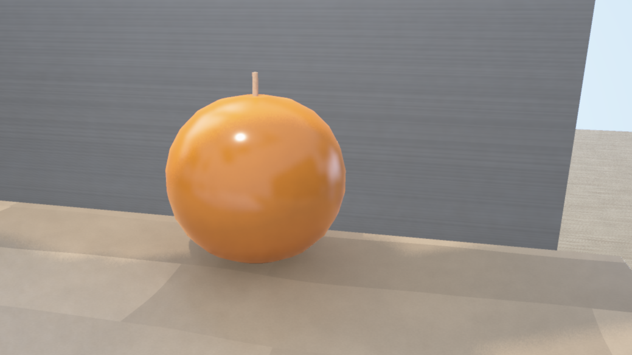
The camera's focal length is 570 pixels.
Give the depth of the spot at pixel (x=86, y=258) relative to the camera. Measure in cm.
25.9 centimetres.
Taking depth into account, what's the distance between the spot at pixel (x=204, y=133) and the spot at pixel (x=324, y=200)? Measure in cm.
5.6 centimetres.
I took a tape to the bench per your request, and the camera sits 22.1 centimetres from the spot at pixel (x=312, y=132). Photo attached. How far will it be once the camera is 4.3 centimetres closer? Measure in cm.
17.8 centimetres.
